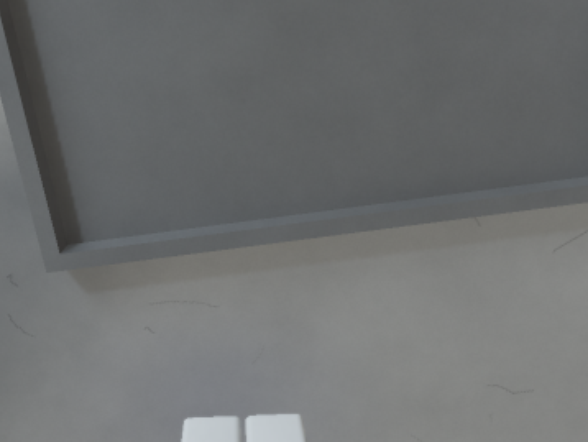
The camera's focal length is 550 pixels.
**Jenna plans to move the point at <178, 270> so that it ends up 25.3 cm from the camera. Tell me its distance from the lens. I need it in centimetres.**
20

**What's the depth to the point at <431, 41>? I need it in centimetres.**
18.2

